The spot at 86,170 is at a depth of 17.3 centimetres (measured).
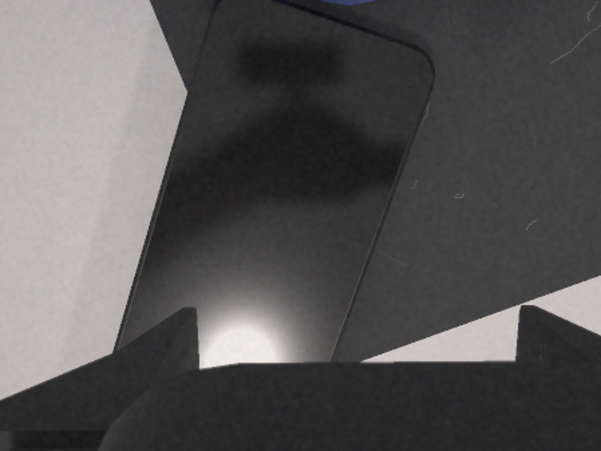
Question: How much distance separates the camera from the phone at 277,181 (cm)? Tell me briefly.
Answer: 16.8 cm from the camera.

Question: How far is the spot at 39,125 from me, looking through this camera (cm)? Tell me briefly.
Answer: 17 cm.

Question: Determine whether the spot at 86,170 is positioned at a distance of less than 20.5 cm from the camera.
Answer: Yep

